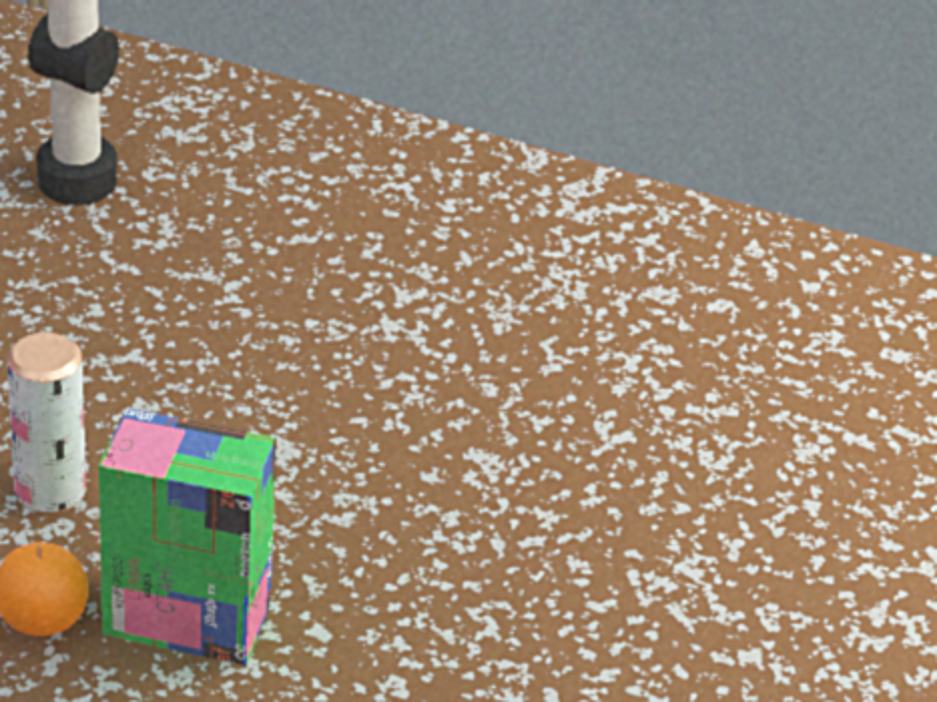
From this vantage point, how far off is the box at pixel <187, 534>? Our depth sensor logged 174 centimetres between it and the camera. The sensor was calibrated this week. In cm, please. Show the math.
Depth ≈ 174.0 cm (from the question)
There's nothing to calculate: the depth is 174.0 cm.
